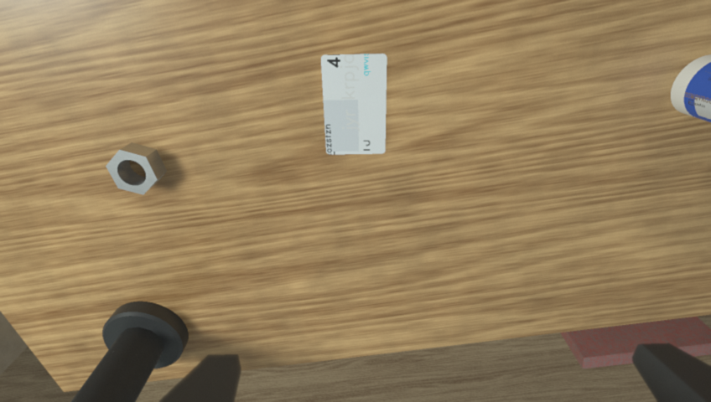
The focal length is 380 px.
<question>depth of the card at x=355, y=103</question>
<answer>about 33 centimeters</answer>
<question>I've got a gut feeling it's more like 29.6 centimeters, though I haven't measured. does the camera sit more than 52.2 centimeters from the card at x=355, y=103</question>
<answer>no</answer>
